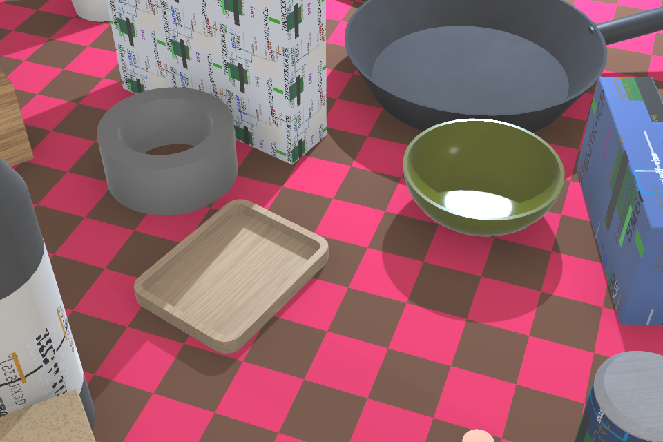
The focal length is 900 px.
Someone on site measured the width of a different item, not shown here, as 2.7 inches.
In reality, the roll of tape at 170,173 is 4.1 inches wide.
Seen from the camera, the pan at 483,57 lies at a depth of 34.7 inches.
